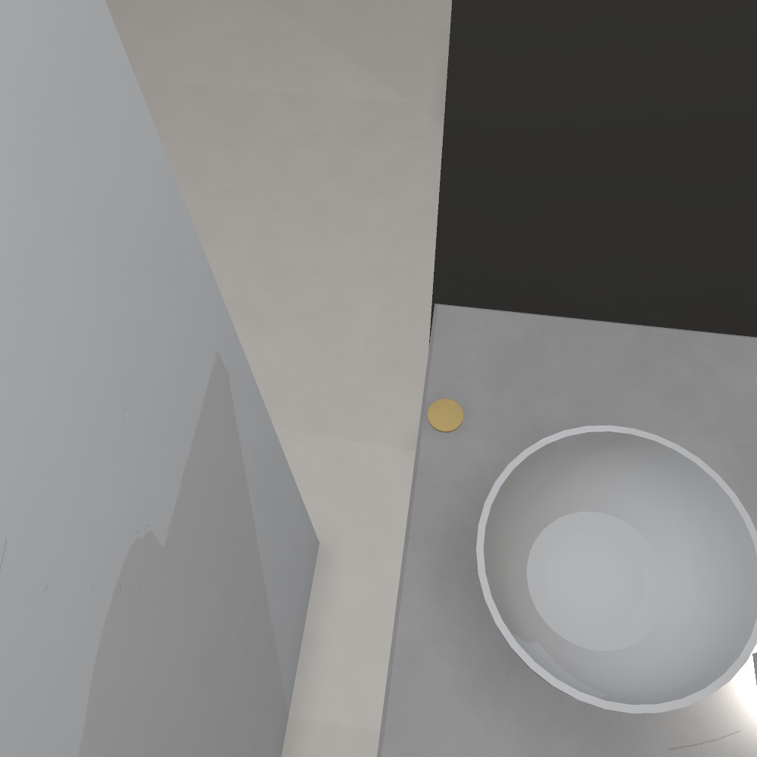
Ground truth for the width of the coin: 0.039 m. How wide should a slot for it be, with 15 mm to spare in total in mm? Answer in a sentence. Going by the figure you gave, it's 54 mm.
